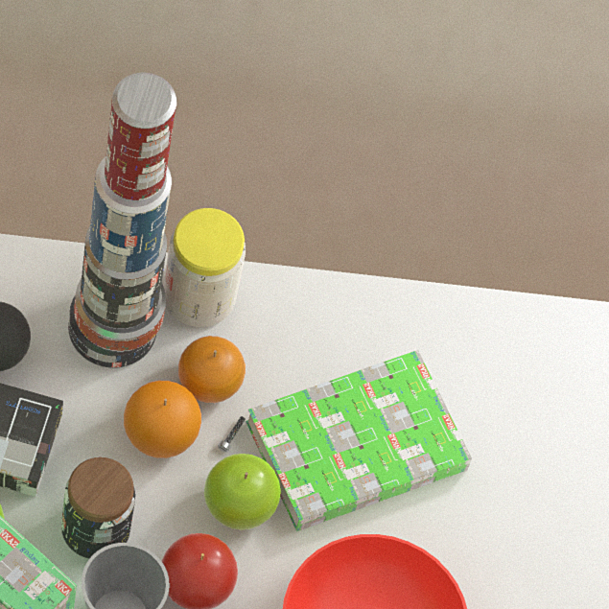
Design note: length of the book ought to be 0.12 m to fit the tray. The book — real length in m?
0.18 m.

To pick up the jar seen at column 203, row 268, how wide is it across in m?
0.07 m.

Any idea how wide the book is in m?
0.12 m.

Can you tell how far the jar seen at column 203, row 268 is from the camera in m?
2.74 m.

